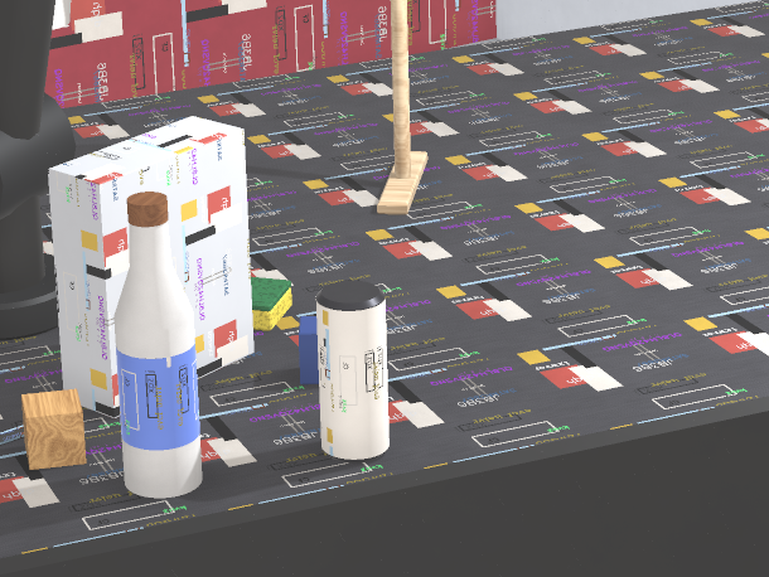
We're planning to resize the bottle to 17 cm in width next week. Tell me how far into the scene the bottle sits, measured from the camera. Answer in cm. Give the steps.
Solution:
True size ~ 5.8 cm
Edge pixels: (116, 346), (195, 342)
Size in the image = sqrt((195 - 116)**2 + (346 - 342)**2) = 79 px
Focal length ~ 2420 px
Distance from the camera = focal length * true size / size in the image = 2420 * 5.8 / 79 = 177.7 cm
